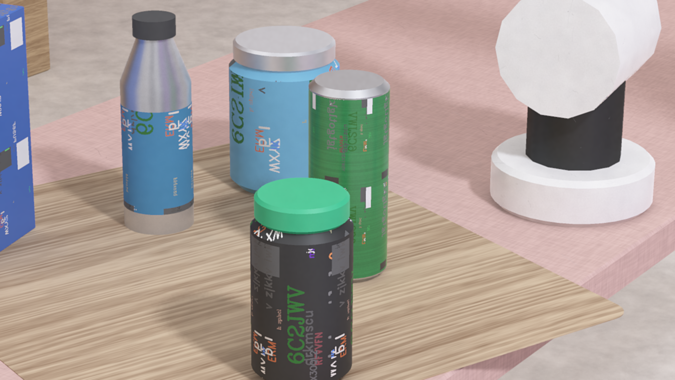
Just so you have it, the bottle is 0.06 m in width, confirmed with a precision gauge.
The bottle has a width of 0.06 m.
